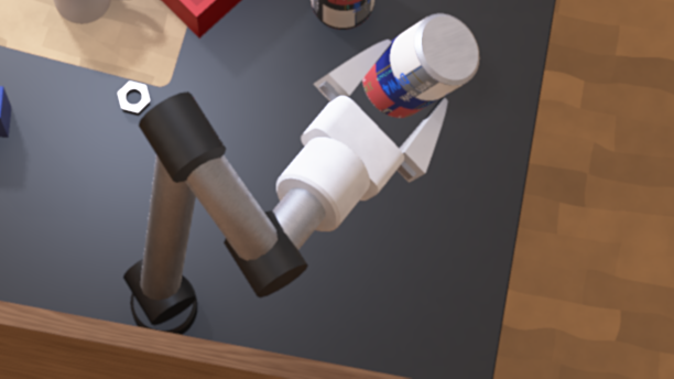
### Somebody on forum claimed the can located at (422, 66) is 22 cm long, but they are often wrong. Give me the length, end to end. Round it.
12 cm

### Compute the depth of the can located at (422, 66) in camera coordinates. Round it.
230 cm

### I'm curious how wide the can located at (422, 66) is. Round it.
7 cm

